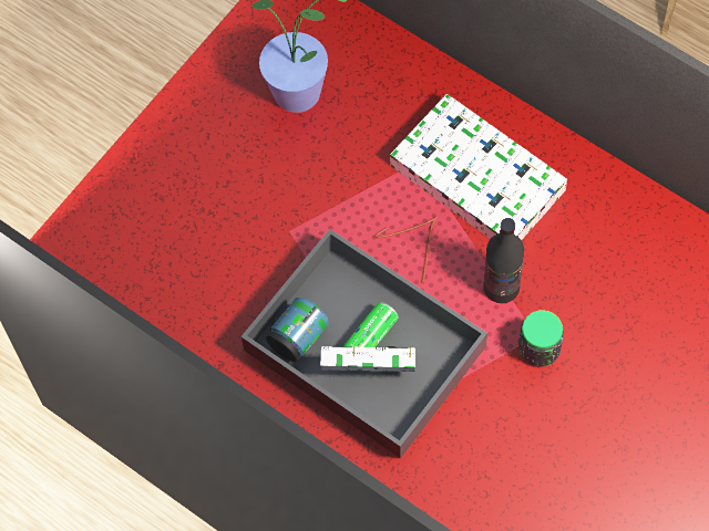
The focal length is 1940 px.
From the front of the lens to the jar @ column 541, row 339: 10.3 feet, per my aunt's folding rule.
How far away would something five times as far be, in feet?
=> It works out to 51.5 feet.
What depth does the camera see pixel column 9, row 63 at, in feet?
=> The camera is 13.7 feet from pixel column 9, row 63.
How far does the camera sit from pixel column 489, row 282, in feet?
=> The camera is 10.5 feet from pixel column 489, row 282.
